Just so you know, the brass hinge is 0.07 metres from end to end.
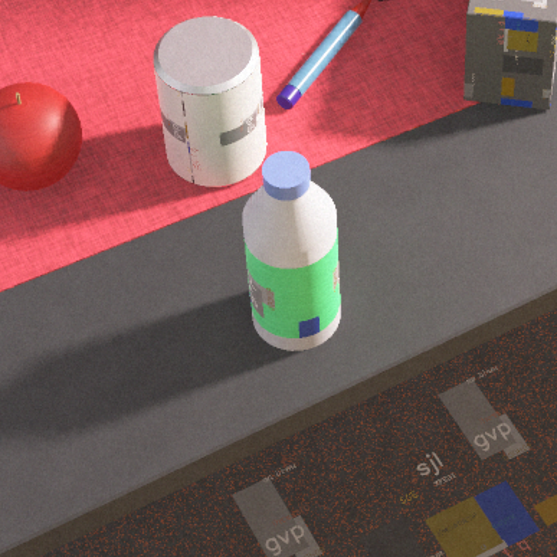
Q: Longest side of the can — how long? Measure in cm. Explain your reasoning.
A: Distance ≈ 136.1 cm
Opposite edges: (201, 18), (222, 185)
Size in pixels = √((222 − 201)² + (185 − 18)²) = 168 px
Focal length ≈ 1910 px
Real size = distance × size in pixels / focal length = 136.1 × 168 / 1910 = 12.0 cm
